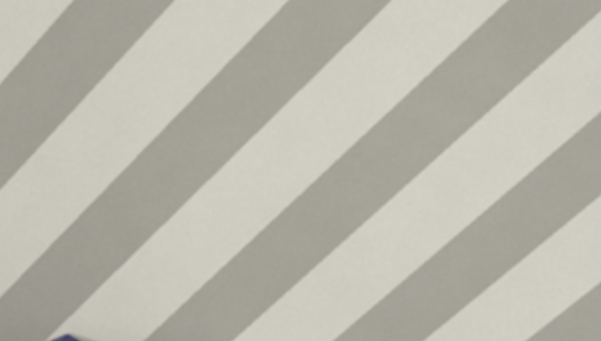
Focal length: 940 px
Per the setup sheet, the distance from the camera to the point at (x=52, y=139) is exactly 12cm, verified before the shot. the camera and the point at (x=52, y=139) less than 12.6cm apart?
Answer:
Yes
